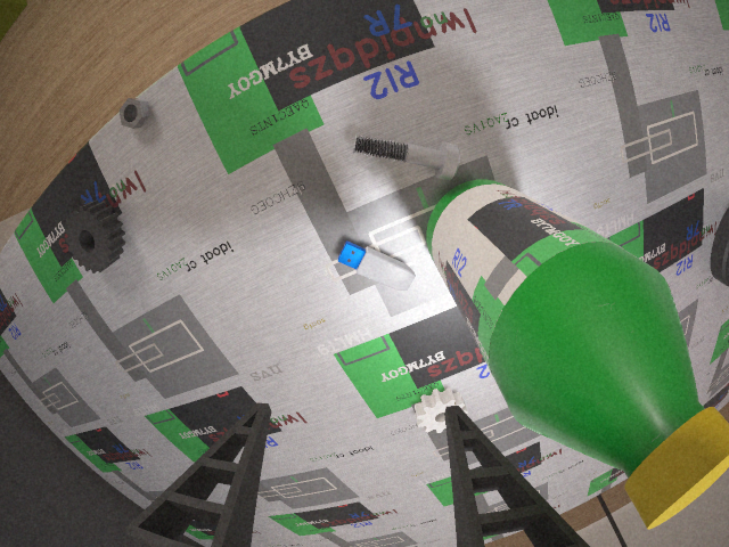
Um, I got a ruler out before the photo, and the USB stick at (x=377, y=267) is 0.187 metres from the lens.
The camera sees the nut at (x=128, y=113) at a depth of 0.146 metres.
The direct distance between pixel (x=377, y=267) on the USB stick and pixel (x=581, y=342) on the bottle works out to 0.129 metres.
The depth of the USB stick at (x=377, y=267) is 0.187 metres.
